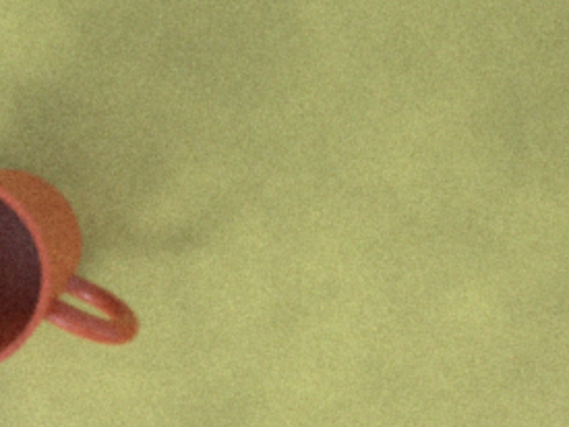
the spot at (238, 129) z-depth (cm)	35.2
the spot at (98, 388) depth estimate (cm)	34.8
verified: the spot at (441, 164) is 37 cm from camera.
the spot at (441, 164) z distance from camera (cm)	37
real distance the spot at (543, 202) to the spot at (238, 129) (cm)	15.4
